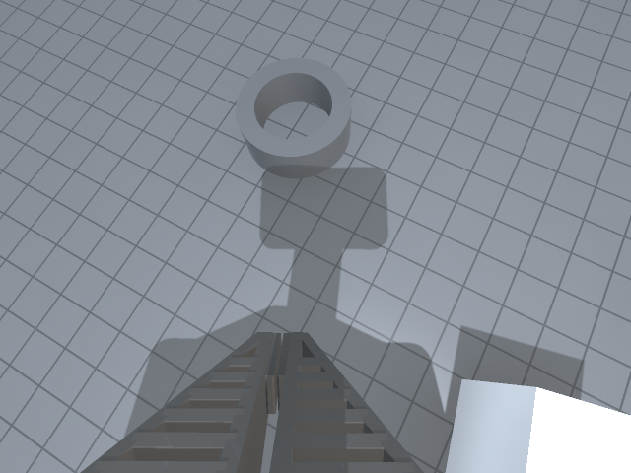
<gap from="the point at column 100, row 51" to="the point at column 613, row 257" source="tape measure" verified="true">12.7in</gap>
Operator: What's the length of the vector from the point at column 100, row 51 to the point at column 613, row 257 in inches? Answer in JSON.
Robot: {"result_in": 12.7}
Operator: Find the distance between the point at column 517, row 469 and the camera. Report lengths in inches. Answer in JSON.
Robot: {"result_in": 4.3}
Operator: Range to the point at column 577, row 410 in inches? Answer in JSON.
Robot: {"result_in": 4.2}
